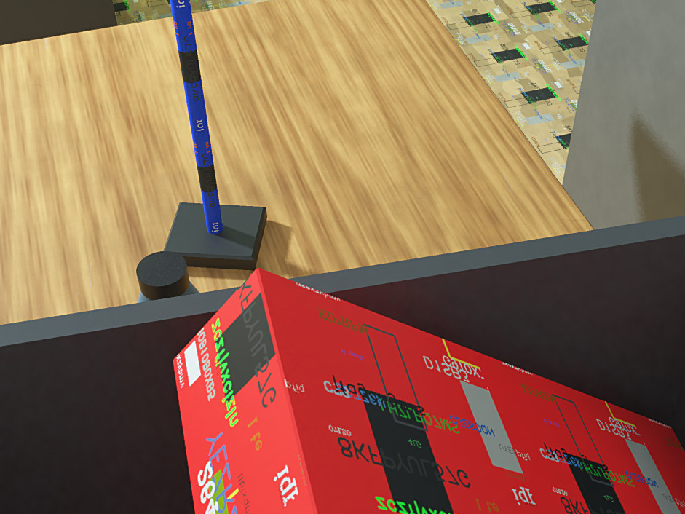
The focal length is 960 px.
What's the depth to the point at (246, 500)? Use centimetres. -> 30.7
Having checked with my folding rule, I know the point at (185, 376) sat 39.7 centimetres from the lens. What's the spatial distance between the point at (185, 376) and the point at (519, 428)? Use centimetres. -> 15.2
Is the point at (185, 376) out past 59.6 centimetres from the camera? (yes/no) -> No
